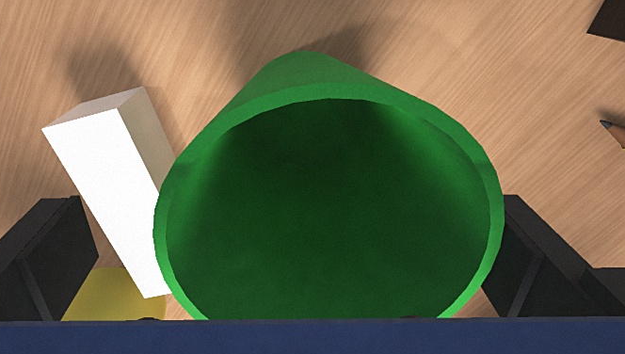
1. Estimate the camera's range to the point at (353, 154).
Maybe 17.1 centimetres.
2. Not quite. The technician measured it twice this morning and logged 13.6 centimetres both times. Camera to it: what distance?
Depth: 13.6 centimetres.
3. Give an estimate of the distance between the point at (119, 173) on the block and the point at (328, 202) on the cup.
It comes to 7 centimetres.
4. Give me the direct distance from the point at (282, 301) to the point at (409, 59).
It comes to 9.2 centimetres.
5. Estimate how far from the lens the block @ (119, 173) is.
Depth: 11.7 centimetres.
